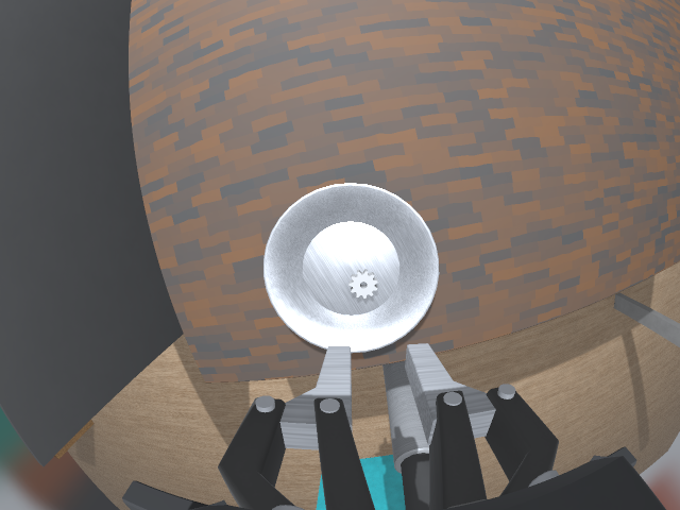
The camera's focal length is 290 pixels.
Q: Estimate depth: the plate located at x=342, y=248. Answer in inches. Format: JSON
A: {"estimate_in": 14}
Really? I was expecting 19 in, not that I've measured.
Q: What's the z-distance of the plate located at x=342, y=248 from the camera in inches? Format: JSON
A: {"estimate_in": 14}
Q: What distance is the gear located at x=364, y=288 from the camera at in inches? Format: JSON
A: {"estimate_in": 13.8}
